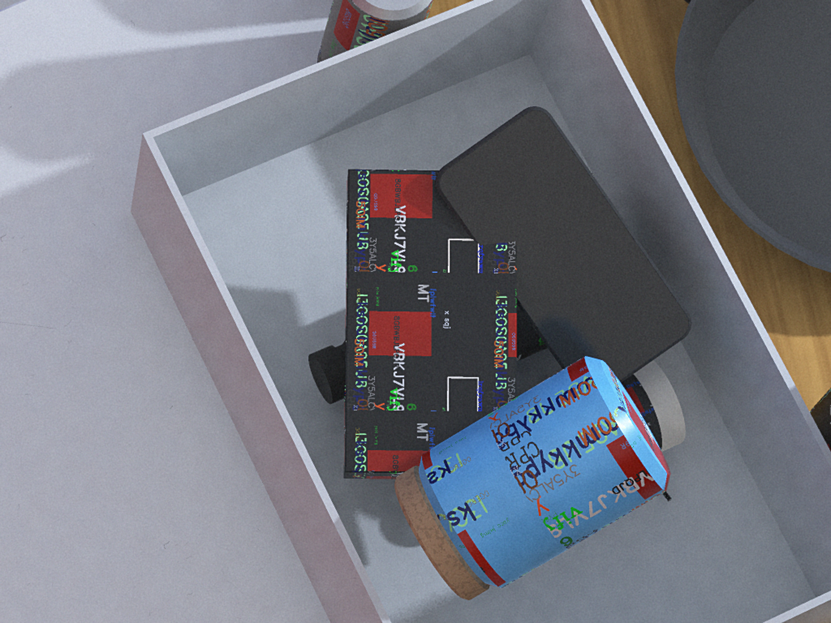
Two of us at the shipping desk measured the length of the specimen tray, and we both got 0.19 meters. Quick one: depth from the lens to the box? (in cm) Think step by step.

Physical size ≈ 15.0 cm
Edges: (429, 448), (432, 170)
Apparent size = √((432 − 429)² + (448 − 170)²) = 278 px
Focal length ≈ 3150 px
Distance = focal length × physical size ÷ apparent size = 3150 × 15.0 ÷ 278 = 170.0 cm
